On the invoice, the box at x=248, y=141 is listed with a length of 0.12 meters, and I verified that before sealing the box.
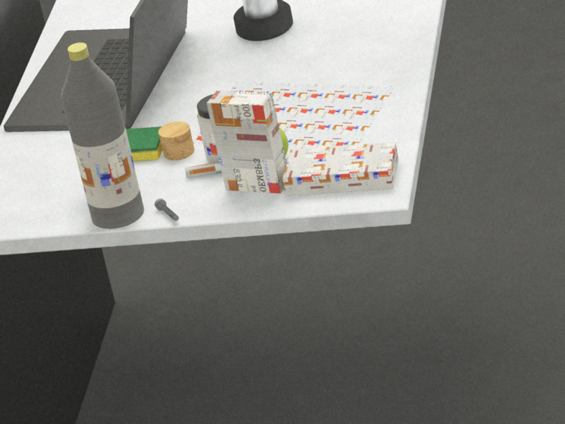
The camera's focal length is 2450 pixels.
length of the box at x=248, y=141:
0.12 meters
